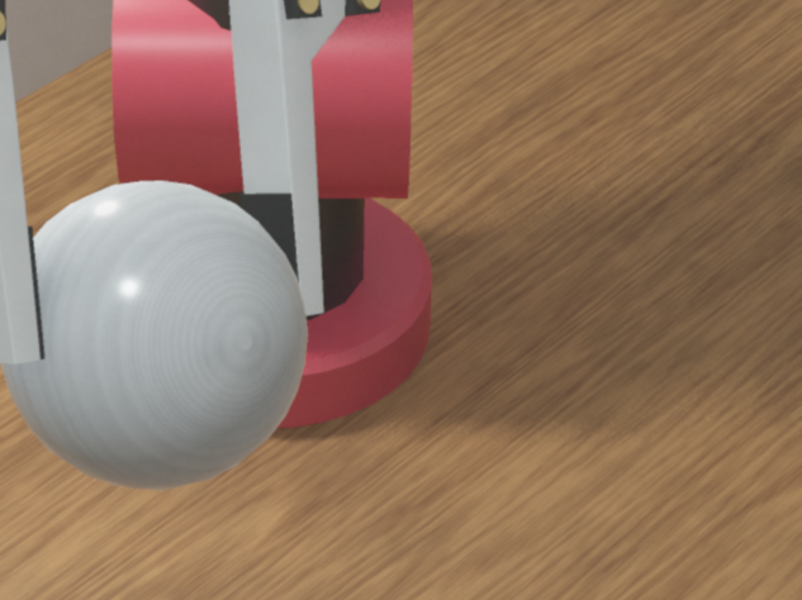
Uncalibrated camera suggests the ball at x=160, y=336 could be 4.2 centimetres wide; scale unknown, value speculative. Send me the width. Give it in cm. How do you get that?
Depth ≈ 41.7 cm
Endpoints: (41, 306), (301, 373)
Size in pixels = √((301 − 41)² + (373 − 306)²) = 268 px
Focal length ≈ 2350 px
Physical size = depth × size in pixels ÷ focal length = 41.7 × 268 ÷ 2350 = 4.8 cm
